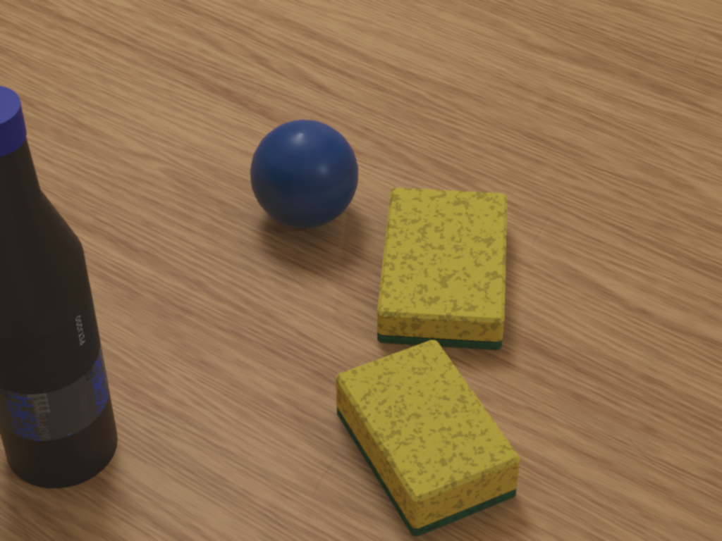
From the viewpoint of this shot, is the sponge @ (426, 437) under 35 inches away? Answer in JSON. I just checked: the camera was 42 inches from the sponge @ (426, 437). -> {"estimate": false}
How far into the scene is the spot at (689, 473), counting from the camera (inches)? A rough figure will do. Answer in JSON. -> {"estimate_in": 43}
